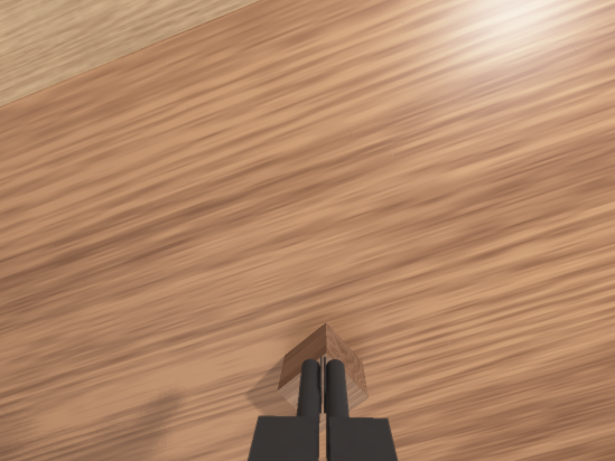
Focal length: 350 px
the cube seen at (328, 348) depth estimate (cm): 26
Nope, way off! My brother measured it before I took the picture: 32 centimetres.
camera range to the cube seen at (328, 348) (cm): 32
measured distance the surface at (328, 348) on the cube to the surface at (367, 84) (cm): 24
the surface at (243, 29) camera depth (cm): 31
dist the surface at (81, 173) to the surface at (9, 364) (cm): 23
